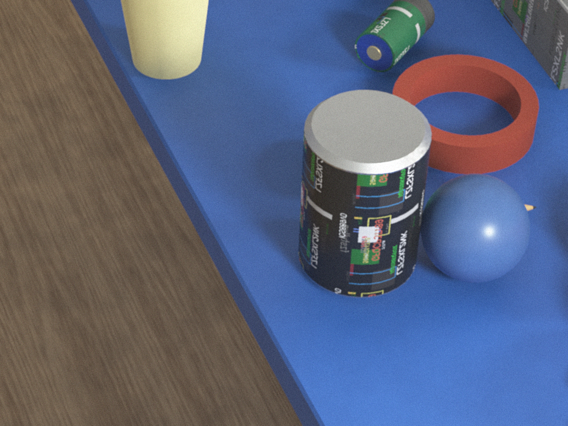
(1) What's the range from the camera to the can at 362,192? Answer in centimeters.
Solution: 84.7
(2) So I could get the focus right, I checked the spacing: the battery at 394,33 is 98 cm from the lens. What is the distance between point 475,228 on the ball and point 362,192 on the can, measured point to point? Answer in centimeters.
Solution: 7.2
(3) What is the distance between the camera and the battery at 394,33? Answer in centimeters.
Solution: 98
